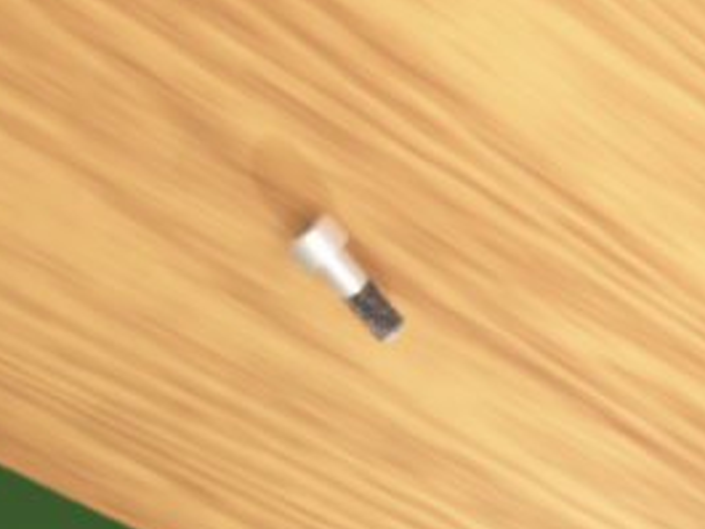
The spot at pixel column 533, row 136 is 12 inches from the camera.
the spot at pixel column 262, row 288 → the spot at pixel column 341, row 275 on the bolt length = 1.8 inches.
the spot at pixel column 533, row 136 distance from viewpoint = 12 inches.
